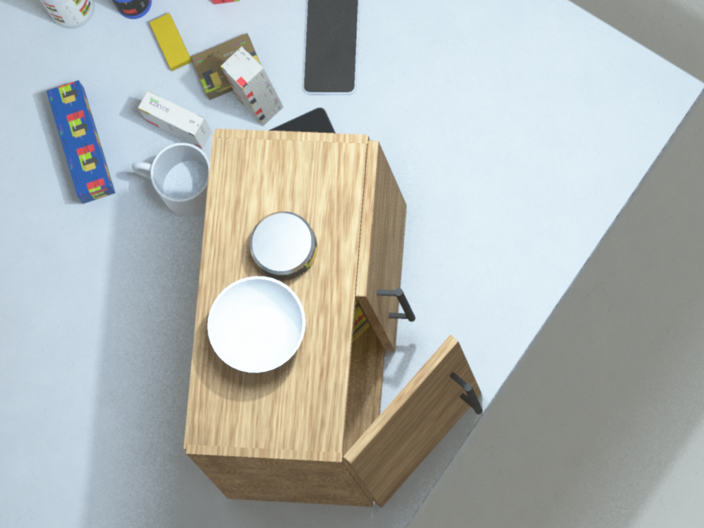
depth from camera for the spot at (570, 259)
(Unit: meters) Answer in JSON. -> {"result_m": 4.79}
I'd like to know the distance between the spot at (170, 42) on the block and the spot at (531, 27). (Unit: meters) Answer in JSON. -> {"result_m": 0.51}
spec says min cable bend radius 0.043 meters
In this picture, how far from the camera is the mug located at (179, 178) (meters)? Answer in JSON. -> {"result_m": 4.89}
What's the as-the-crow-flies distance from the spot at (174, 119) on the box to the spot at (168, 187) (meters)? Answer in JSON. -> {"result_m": 0.11}
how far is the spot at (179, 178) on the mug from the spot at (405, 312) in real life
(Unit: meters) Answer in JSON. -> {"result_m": 0.43}
